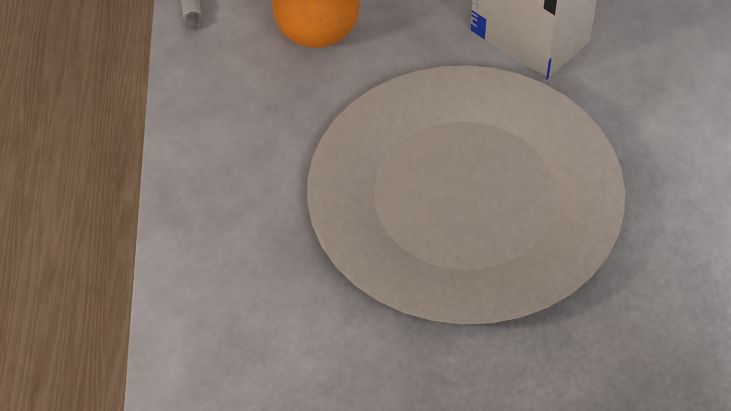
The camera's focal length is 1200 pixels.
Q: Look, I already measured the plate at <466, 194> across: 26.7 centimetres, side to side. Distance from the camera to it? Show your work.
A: Actual size ≈ 26.7 cm (your figure)
Endpoints: (307, 194), (624, 194)
Apparent size = 624 - 307 = 317 px
Distance from the camera = focal length * actual size / apparent size = 1200 * 26.7 / 317 = 101.1 cm
